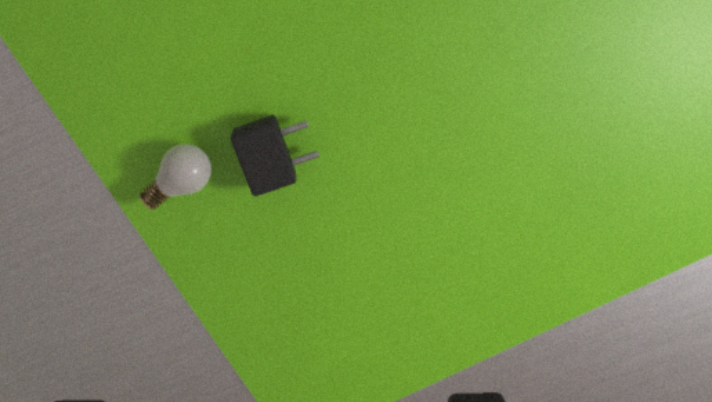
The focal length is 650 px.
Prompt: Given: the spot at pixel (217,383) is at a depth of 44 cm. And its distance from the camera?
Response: 44 cm.

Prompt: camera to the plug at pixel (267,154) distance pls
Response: Approx. 36.4 cm.

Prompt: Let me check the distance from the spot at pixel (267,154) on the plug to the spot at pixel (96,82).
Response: Approx. 10.9 cm.

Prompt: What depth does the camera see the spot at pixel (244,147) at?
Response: Approx. 36.1 cm.

